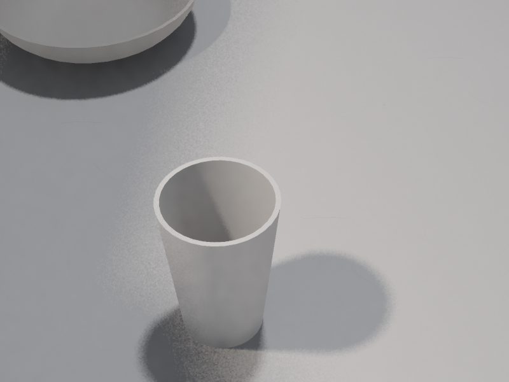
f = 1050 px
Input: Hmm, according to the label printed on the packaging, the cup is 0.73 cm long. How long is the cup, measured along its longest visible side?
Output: That 0.73 cm doesn't fit this picture. I'd estimate 11.6 cm.
